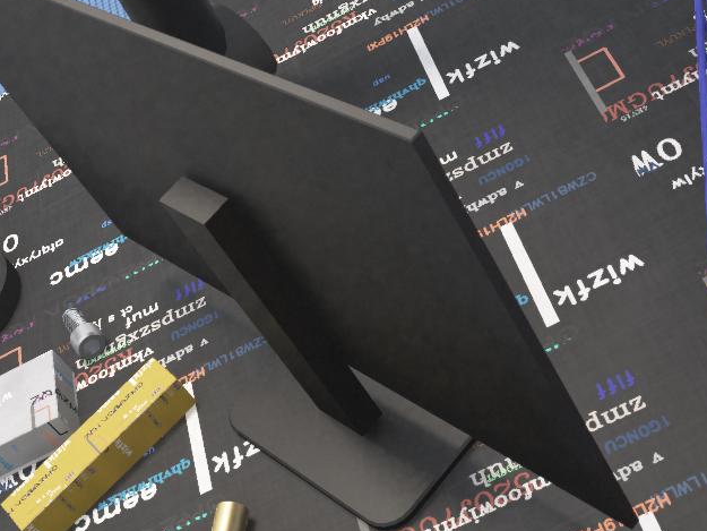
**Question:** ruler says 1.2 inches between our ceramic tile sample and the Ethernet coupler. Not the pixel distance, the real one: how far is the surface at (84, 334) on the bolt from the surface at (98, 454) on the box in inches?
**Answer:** Around 6.2 inches.

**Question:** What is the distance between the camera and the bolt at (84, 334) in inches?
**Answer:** The bolt at (84, 334) sits about 53.1 inches away.

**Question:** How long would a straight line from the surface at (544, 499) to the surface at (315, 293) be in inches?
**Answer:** approx 9 inches

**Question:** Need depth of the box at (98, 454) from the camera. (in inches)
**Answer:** Its depth is about 48.5 inches.

